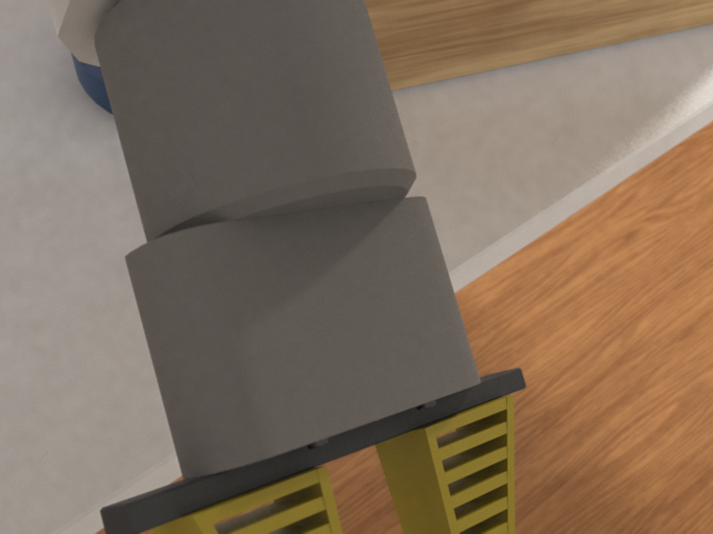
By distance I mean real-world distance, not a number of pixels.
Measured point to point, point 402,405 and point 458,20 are 16.2 in apart.
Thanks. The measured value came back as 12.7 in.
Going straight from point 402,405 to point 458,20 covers 12.7 in.
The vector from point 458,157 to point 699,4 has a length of 6.7 in.
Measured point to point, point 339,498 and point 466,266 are 22.3 in apart.
